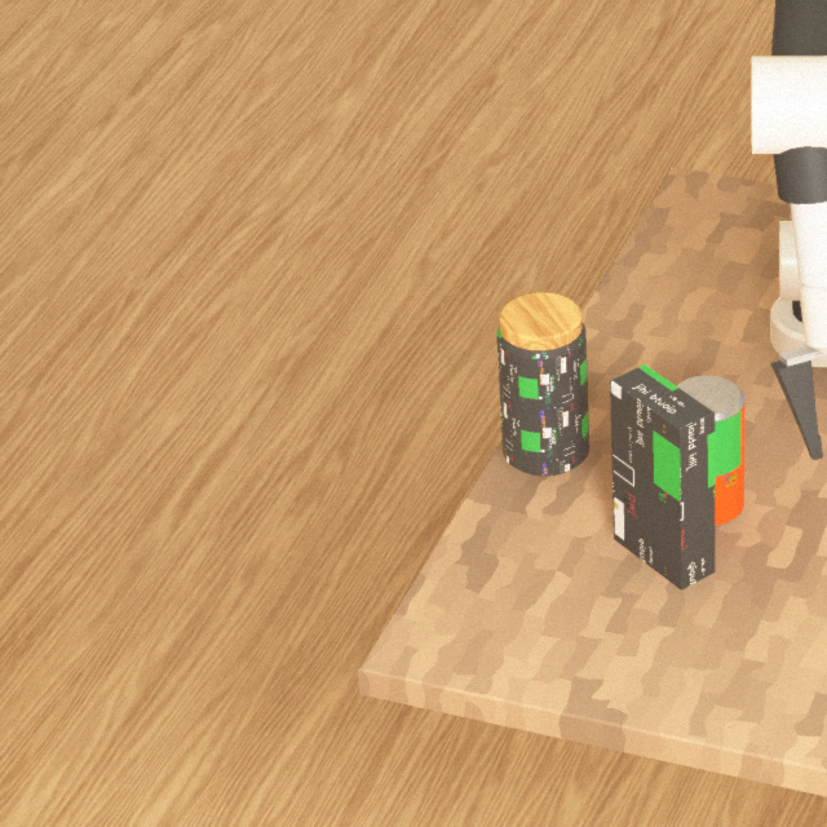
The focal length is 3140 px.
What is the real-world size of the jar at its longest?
Around 0.16 metres long.

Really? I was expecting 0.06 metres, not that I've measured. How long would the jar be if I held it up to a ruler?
around 0.16 metres

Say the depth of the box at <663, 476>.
Maybe 2.62 metres.

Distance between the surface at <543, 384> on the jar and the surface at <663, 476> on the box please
Straight line: 0.18 metres.

